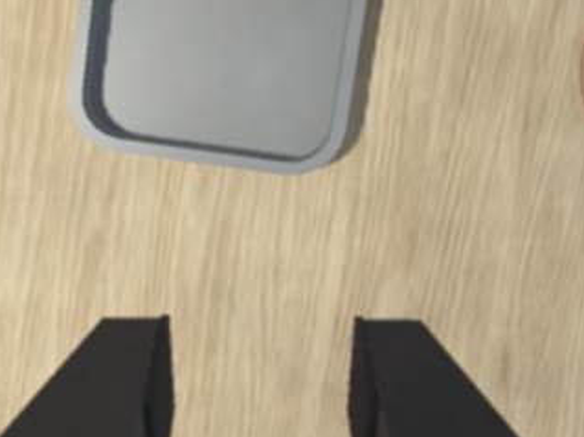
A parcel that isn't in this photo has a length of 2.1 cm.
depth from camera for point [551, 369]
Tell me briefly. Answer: Depth: 40 cm.
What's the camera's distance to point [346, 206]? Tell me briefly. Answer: It's about 37.5 cm away.
